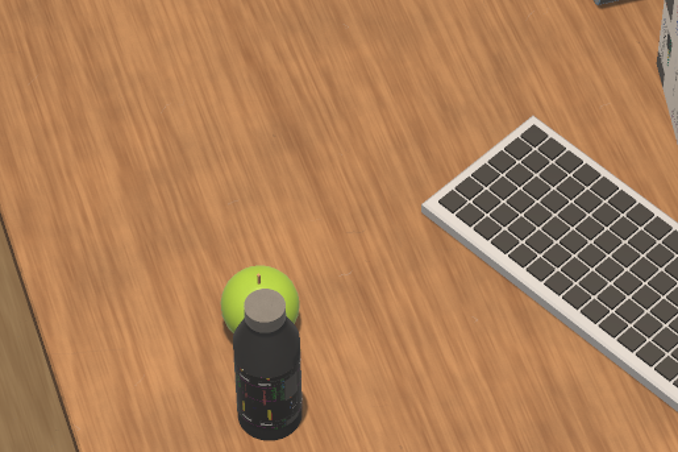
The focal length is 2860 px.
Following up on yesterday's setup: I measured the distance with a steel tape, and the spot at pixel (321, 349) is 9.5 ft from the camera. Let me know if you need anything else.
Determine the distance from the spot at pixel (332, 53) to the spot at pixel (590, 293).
approximately 1.4 ft
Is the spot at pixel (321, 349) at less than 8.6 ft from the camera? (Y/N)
N
